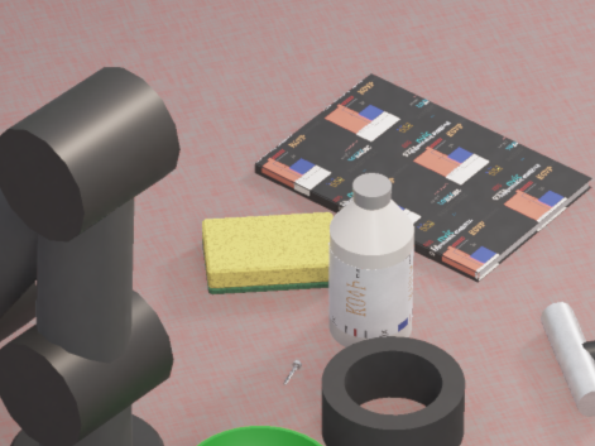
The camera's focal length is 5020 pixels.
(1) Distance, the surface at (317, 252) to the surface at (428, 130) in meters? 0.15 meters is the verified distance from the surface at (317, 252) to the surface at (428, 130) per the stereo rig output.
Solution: 0.15
